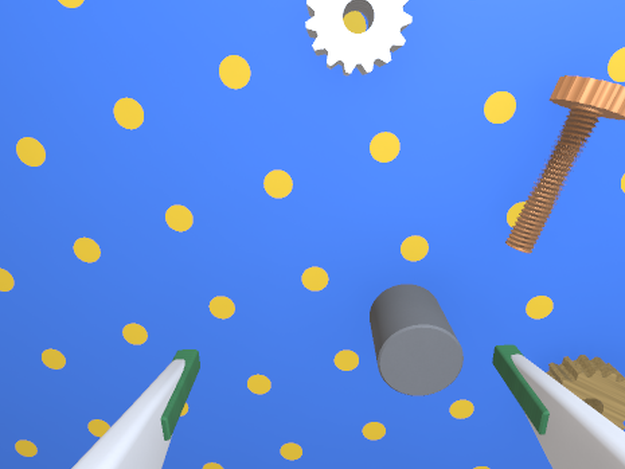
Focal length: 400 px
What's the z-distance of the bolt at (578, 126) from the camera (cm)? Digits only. 13
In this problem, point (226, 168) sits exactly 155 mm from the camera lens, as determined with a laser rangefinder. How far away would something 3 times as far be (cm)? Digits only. 46.5
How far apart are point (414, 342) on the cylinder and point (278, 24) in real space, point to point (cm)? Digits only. 12
